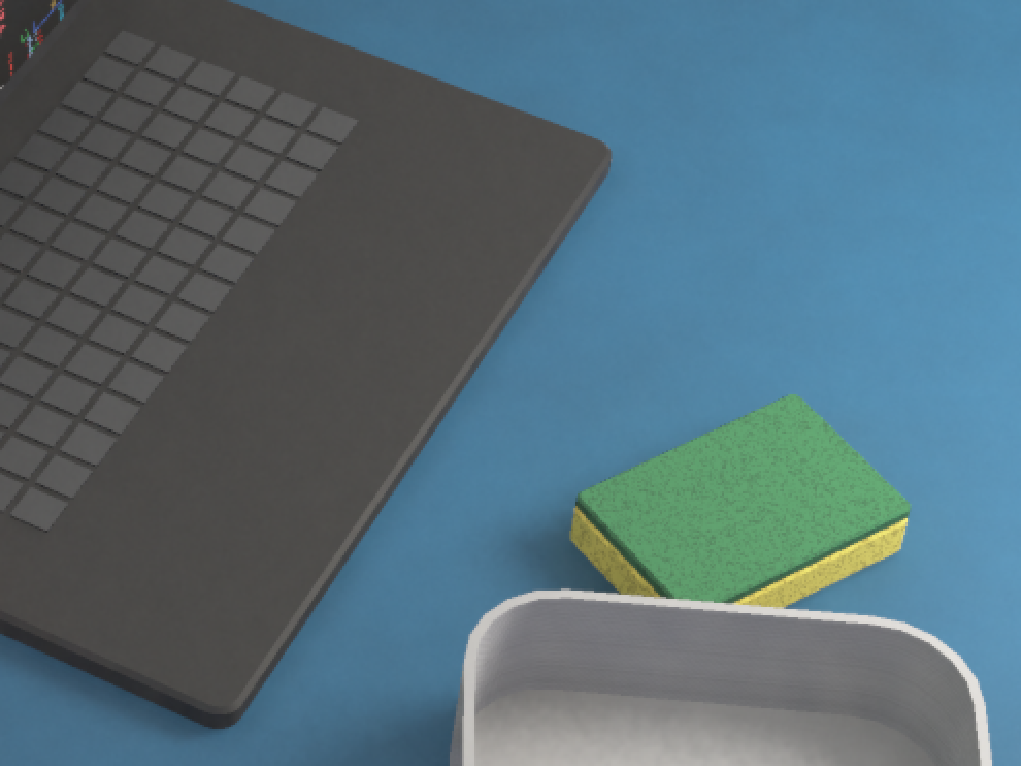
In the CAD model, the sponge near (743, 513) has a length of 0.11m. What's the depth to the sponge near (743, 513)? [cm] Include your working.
True span: about 11.0 cm, as given
Edge pixels: (611, 582), (867, 463)
Span in the image = sqrt((867 - 611)^2 + (582 - 463)^2) = 282 px
Focal length: about 3820 px
Depth = focal length * true span / span in the image = 3820 * 11.0 / 282 = 149.0 cm
